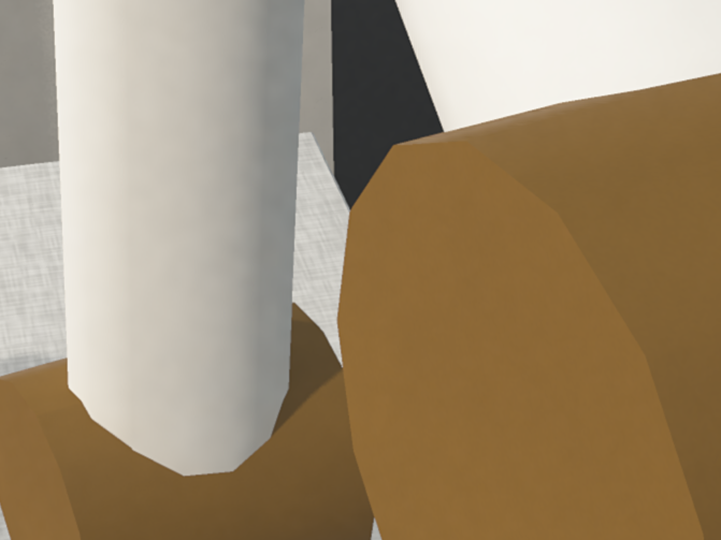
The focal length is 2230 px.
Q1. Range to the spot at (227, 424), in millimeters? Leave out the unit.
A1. 726

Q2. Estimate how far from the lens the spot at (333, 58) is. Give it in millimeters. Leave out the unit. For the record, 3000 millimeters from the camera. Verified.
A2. 3000

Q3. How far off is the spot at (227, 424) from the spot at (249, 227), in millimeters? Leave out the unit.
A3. 77

